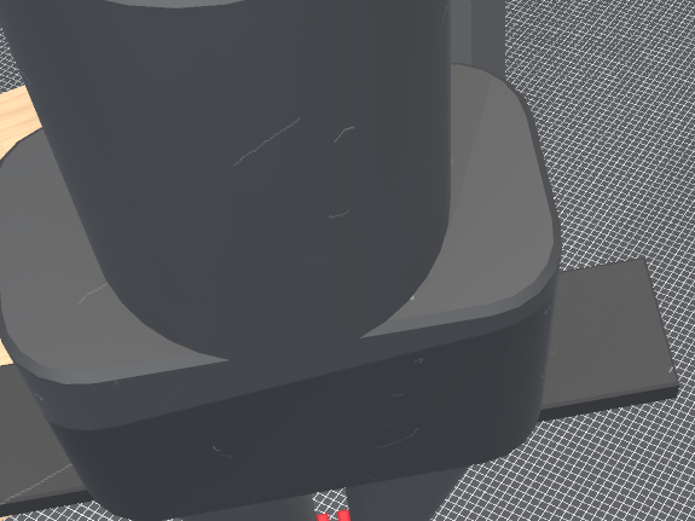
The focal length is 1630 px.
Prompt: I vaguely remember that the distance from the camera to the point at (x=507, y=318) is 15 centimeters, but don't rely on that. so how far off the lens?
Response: Depth: 20.5 centimeters.

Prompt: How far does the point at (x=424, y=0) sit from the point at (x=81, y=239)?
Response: They're about 7.2 centimeters apart.

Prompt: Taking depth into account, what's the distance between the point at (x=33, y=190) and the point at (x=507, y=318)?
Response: I get 6.3 centimeters.

